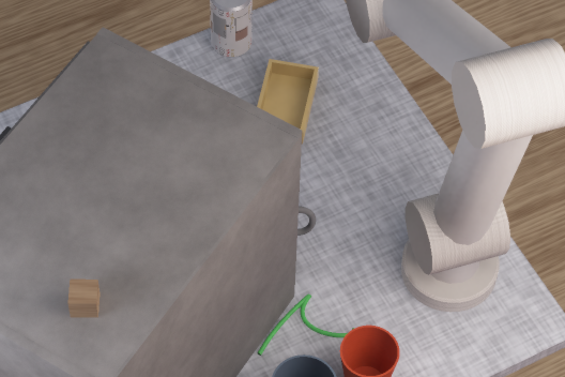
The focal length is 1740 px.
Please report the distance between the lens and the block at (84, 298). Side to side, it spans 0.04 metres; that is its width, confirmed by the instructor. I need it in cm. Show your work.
Actual span ≈ 4.0 cm (given)
Endpoints: (69, 298), (98, 298)
Span in pixels = 98 − 69 = 29 px
Distance from the camera = focal length × actual span / span in pixels = 1740 × 4.0 / 29 = 240.0 cm
